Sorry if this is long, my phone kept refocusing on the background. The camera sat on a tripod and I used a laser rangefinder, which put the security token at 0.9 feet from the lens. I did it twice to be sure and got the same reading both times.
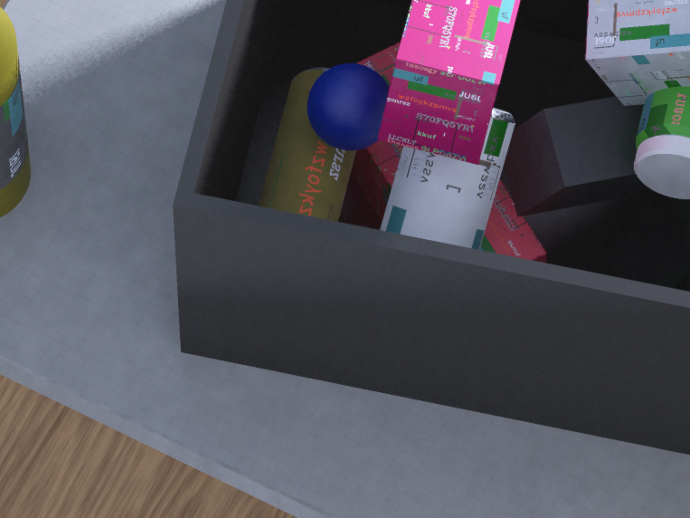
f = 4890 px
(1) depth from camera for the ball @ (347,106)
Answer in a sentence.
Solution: The depth of the ball @ (347,106) is 10.4 feet.
